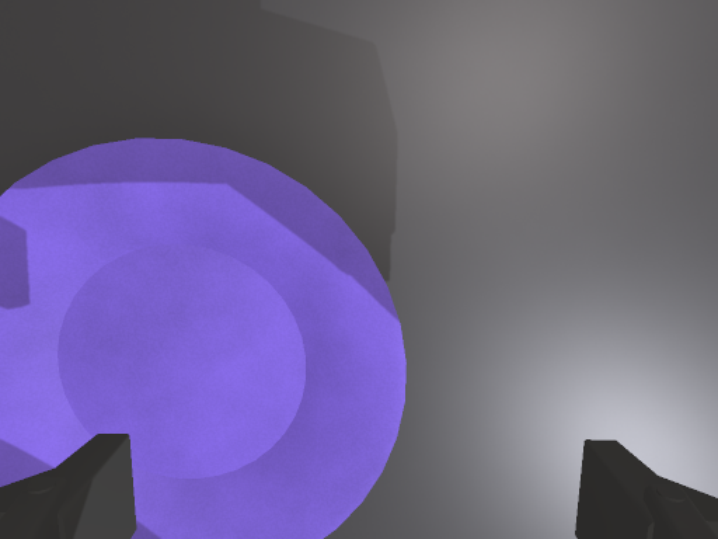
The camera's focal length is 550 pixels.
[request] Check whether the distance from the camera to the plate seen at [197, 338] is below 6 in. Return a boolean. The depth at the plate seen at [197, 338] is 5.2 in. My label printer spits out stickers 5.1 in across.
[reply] true
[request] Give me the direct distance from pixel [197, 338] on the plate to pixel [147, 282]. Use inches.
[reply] around 0.7 in
